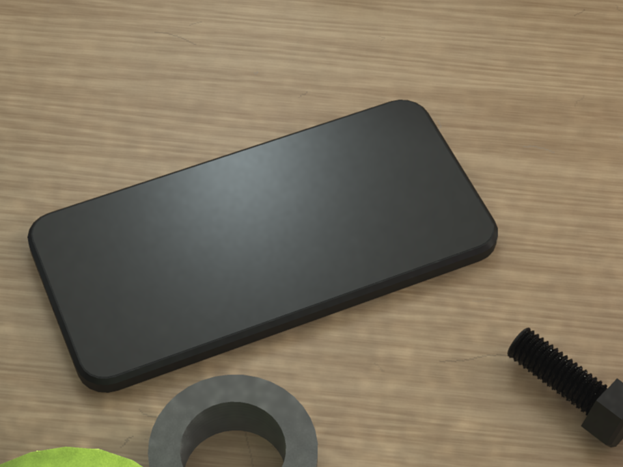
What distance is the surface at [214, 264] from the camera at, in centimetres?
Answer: 49.4 centimetres.
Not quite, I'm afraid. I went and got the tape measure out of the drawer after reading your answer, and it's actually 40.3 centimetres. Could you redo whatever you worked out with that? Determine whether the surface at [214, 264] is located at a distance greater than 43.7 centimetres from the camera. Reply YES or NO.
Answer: NO.
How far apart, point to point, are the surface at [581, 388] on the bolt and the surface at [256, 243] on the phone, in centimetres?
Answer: 9.6 centimetres.
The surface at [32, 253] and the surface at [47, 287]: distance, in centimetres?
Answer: 1.3 centimetres.
